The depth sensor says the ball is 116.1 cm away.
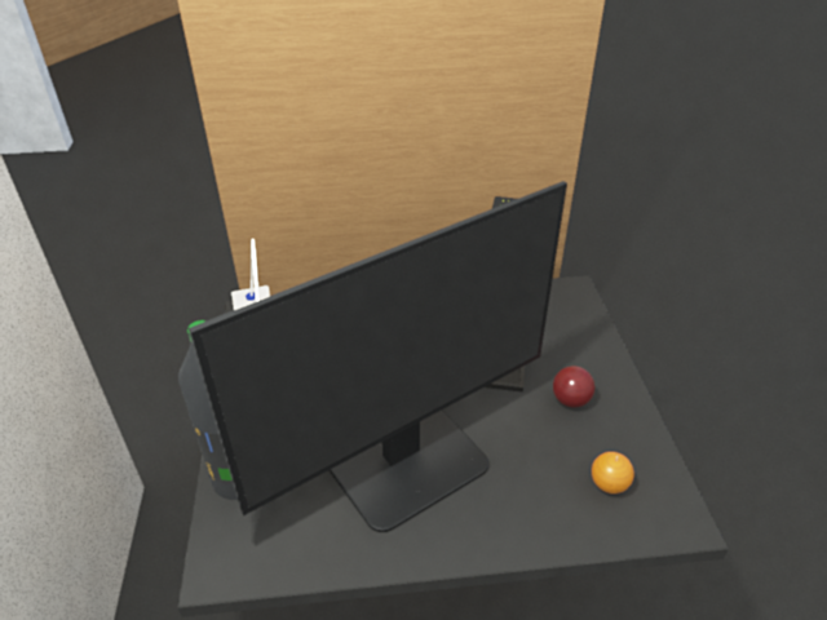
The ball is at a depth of 116.1 cm.
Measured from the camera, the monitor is 92.6 cm away.
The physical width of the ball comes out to 6.7 cm.
